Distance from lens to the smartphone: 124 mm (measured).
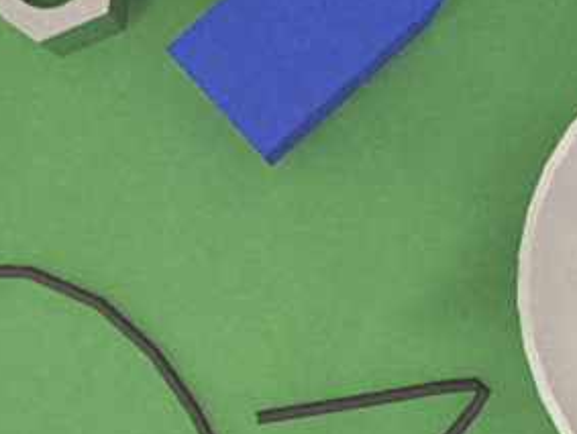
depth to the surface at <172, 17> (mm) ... 242
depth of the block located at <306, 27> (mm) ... 210
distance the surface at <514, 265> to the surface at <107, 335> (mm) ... 129
